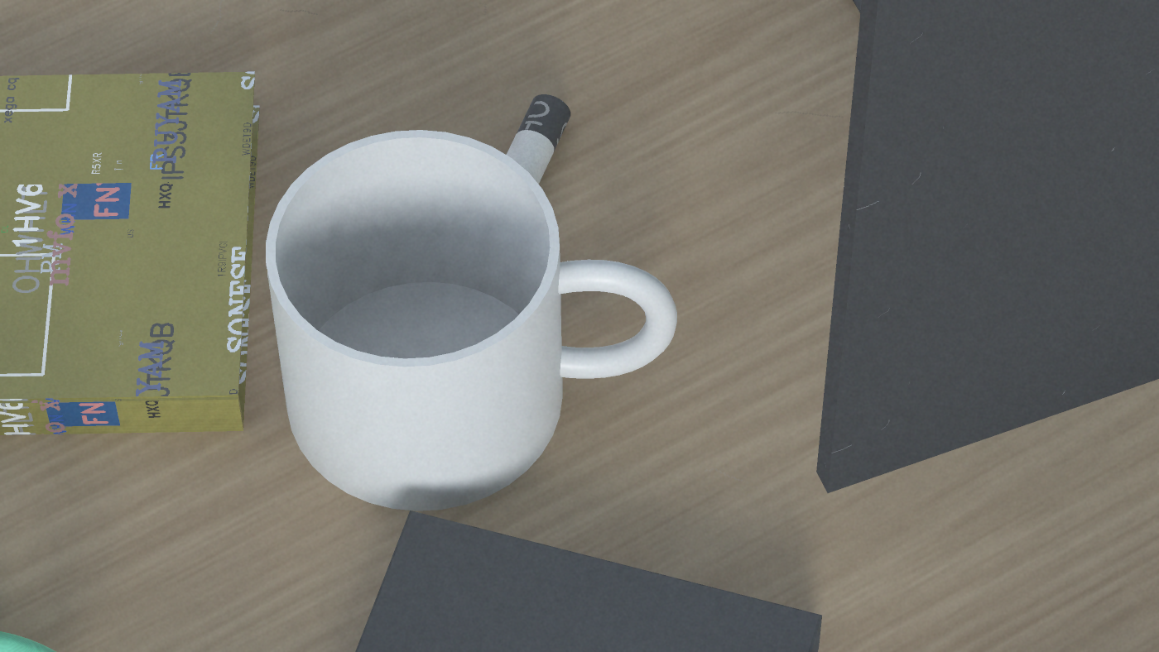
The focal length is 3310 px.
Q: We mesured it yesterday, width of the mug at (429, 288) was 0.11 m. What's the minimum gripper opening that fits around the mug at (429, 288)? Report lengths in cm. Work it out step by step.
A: Physical size = 11.0 cm (given)
So the width is 11.0 cm.
